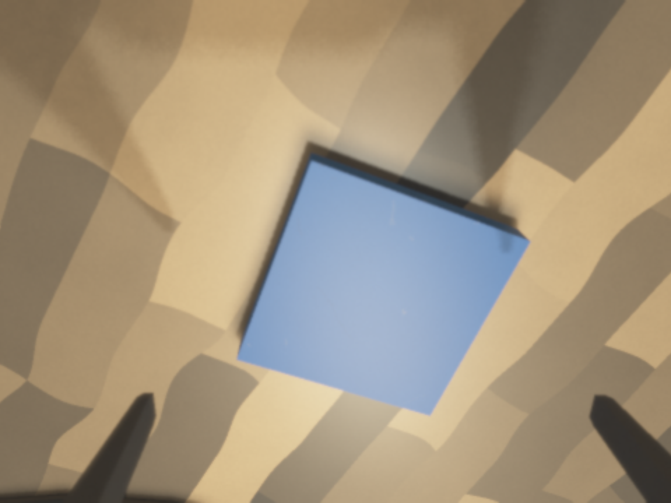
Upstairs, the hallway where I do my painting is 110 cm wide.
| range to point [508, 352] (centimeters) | 14 |
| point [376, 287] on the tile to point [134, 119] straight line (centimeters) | 6 |
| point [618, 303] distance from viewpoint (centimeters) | 14 |
